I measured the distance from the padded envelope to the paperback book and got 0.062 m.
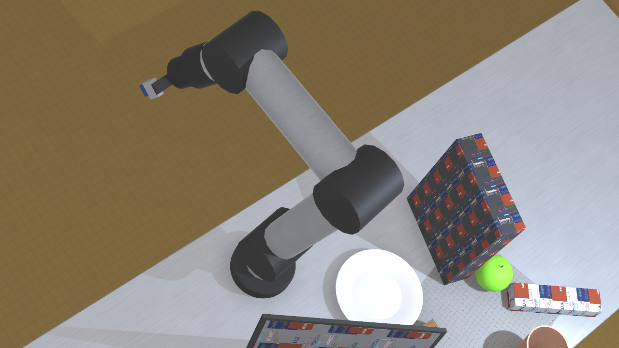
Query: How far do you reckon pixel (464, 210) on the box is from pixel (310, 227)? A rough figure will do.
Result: approx. 0.4 m
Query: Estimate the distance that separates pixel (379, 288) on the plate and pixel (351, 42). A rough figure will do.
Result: approx. 1.3 m
